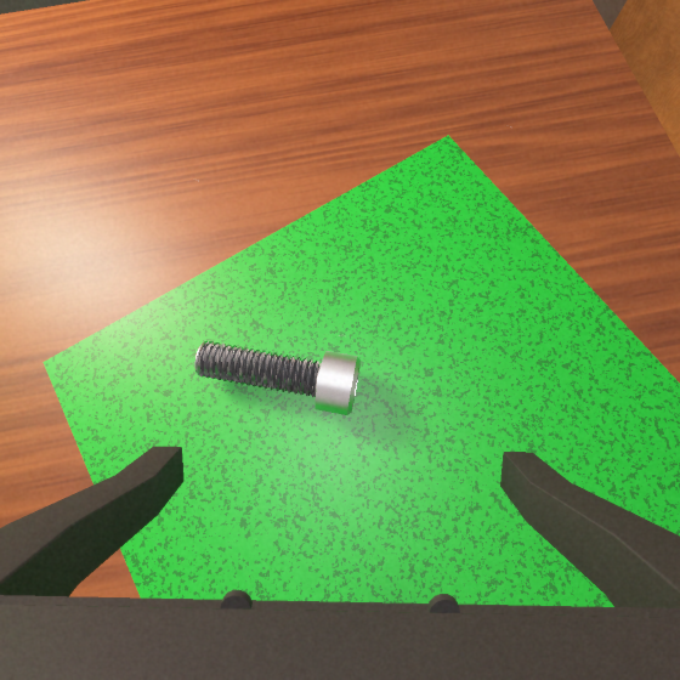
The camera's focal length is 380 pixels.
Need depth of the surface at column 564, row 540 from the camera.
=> ~10 cm
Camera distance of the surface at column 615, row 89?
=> ~27.2 cm
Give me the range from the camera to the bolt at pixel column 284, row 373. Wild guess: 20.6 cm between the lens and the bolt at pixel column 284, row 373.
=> ~19.5 cm
